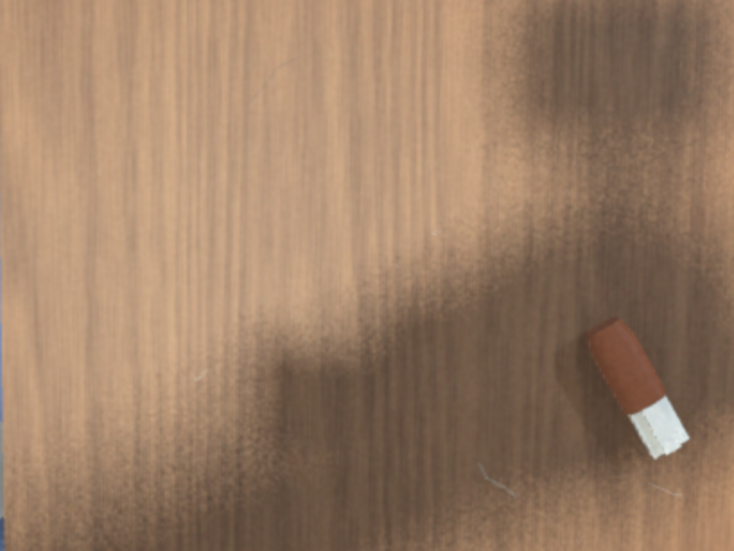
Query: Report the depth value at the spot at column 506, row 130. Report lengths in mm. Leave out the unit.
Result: 309
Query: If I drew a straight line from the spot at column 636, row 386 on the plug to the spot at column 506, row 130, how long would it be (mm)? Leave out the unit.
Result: 83
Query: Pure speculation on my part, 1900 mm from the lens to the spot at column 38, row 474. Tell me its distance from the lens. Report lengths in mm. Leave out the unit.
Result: 319
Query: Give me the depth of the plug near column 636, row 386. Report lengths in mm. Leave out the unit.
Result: 303
